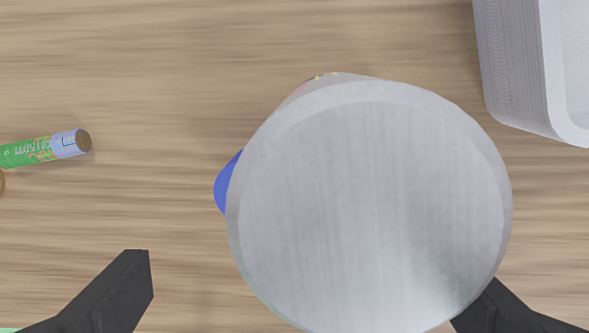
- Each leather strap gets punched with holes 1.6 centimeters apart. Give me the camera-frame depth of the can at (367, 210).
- around 8 centimeters
